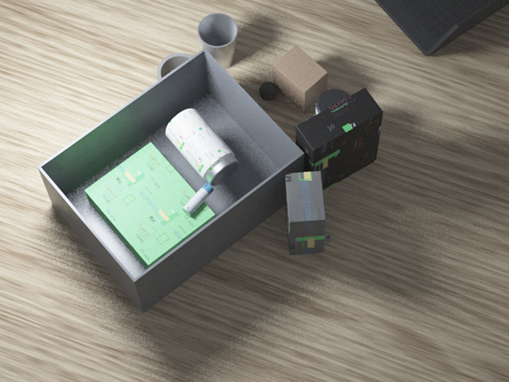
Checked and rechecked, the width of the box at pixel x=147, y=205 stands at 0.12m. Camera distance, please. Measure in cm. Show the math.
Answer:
True span: about 12.0 cm (your figure)
Edges: (115, 233), (181, 176)
Span in pixels = sqrt((181 - 115)^2 + (233 - 176)^2) = 87 px
Focal length: about 1290 px
Depth = focal length * true span / span in pixels = 1290 * 12.0 / 87 = 177.9 cm
